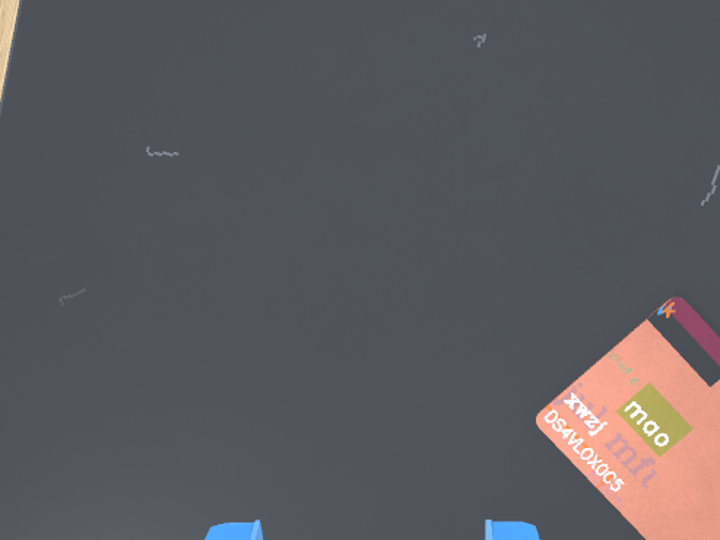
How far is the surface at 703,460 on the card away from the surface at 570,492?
3.9 cm

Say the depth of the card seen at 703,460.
21.1 cm

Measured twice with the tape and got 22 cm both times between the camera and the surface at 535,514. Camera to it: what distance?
22 cm

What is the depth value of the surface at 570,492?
21.8 cm

